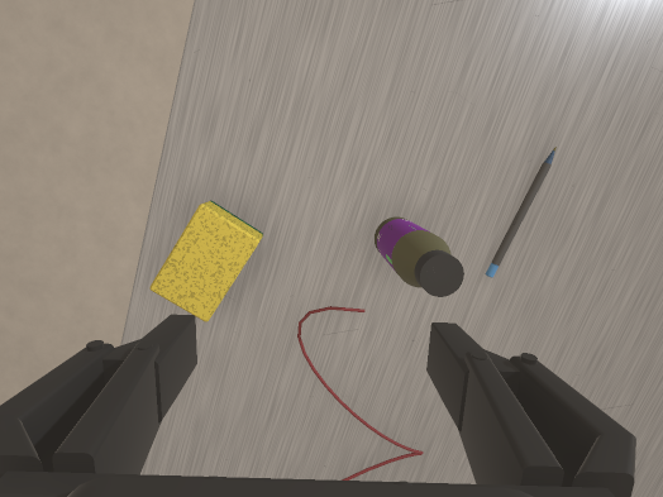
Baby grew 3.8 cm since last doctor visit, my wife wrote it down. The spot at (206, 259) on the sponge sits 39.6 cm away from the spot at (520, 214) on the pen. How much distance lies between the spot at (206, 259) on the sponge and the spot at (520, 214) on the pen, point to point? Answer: 39.6 cm
